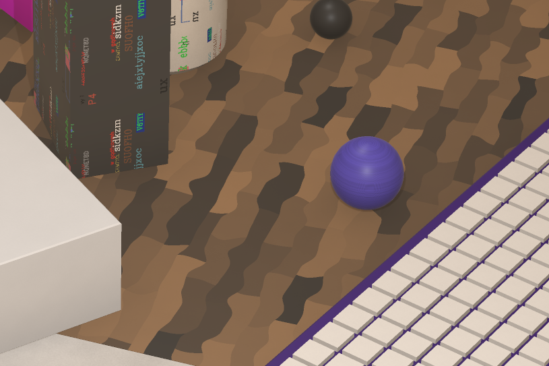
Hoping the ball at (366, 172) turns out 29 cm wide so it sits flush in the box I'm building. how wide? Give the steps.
Depth ≈ 159.4 cm
Endpoints: (330, 173), (403, 173)
Span in the image = 403 - 330 = 73 px
Focal length ≈ 2770 px
Physical span = depth * span in the image / focal length = 159.4 * 73 / 2770 = 4.2 cm
